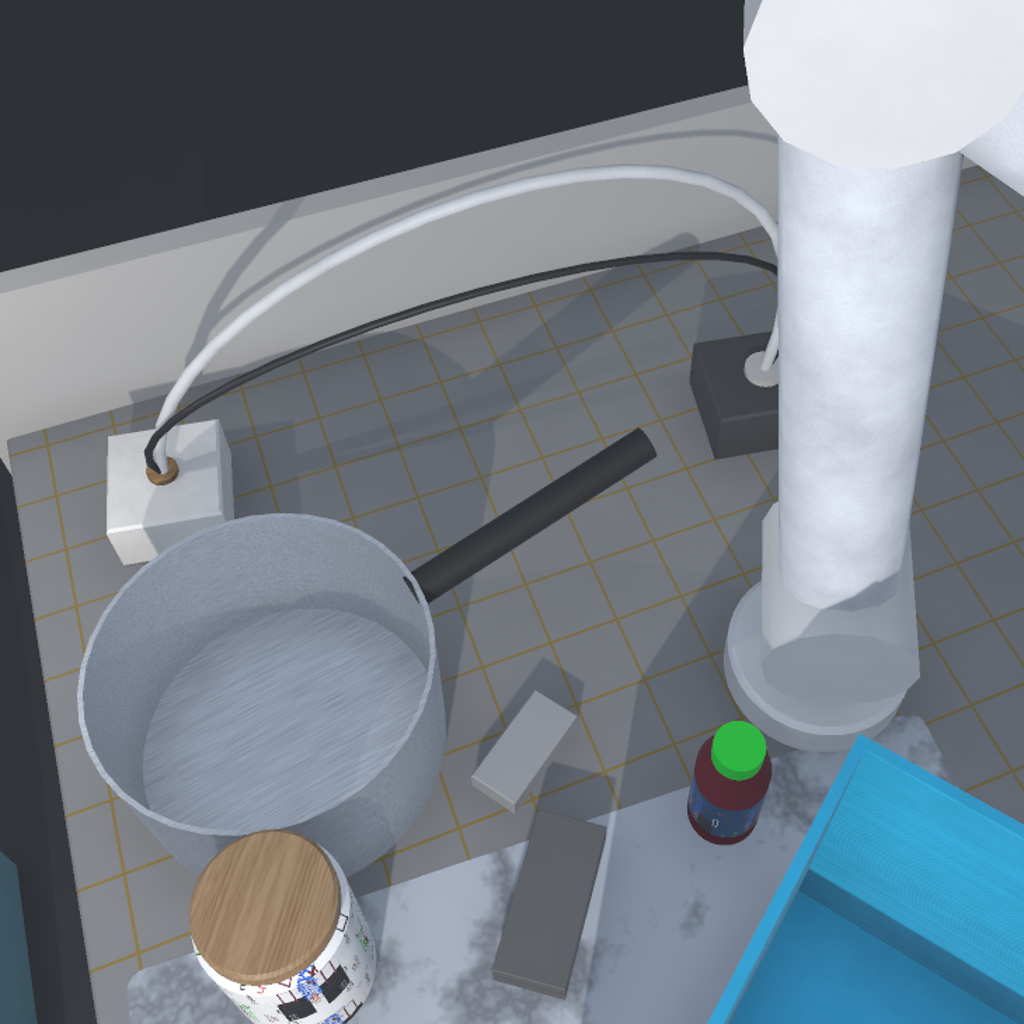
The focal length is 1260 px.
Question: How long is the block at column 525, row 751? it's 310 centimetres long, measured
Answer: It looks closer to 7.2 centimetres, so I'd double-check that 310 centimetres.

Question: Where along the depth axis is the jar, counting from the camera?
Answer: 61.1 centimetres.

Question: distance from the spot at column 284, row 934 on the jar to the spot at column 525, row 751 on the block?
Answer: 21.2 centimetres.

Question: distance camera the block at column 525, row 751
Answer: 79 centimetres.

